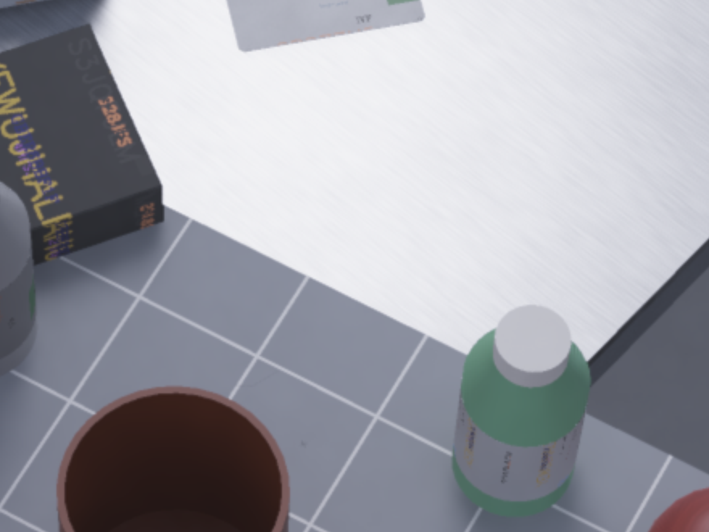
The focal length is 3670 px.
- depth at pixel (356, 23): 165 cm
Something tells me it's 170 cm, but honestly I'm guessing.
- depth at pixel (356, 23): 165 cm
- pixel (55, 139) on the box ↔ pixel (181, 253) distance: 7 cm
